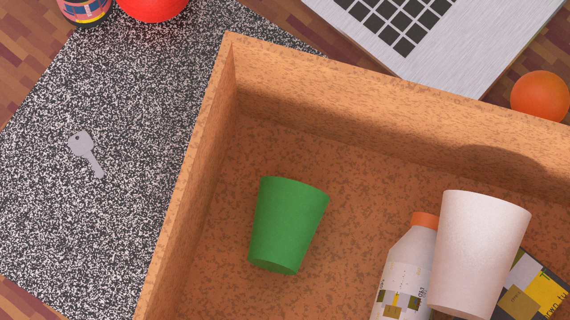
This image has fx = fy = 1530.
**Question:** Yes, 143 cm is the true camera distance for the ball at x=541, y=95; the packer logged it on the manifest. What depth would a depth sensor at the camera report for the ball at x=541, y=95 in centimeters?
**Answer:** 143 cm

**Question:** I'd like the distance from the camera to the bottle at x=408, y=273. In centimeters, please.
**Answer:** roughly 139 cm

